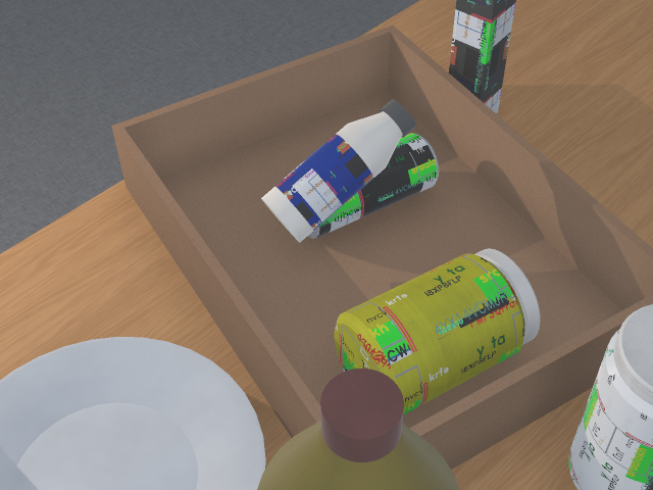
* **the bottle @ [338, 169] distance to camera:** 719 millimetres
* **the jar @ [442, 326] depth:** 634 millimetres
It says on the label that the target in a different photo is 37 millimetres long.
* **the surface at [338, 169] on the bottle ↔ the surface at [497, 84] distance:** 242 millimetres
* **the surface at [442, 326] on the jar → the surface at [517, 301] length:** 65 millimetres
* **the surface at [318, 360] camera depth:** 713 millimetres
